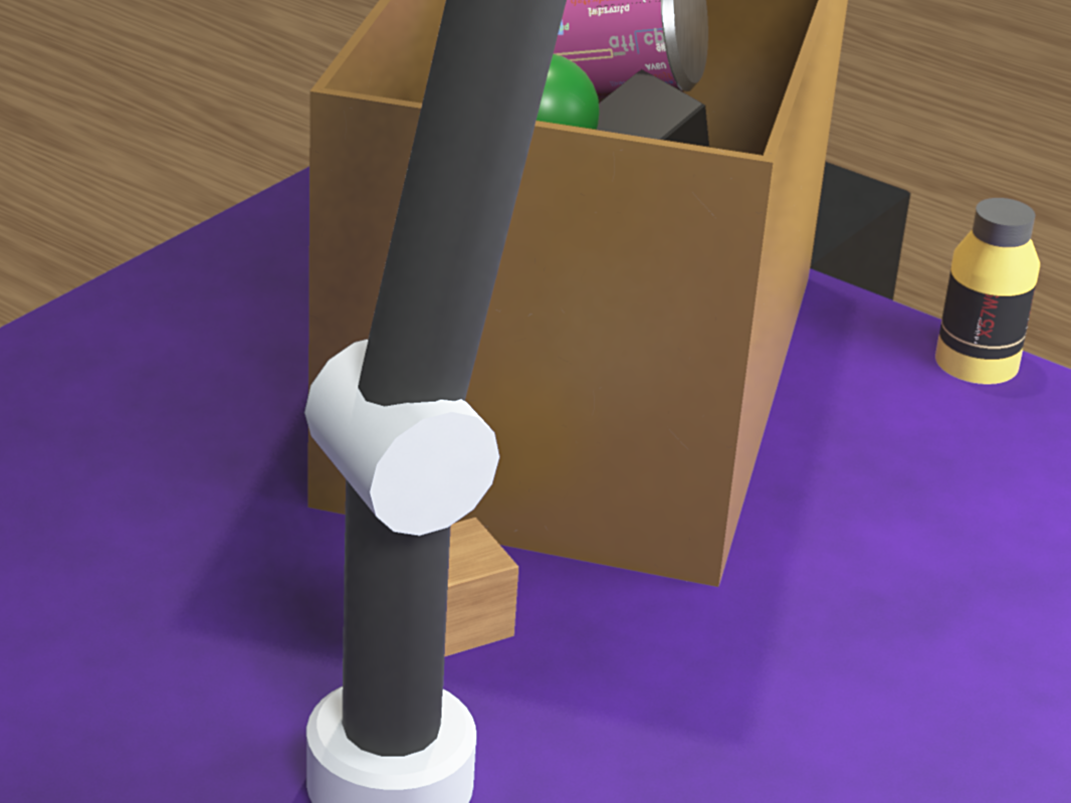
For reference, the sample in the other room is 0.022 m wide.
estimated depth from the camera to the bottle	1.194 m
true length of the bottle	0.098 m
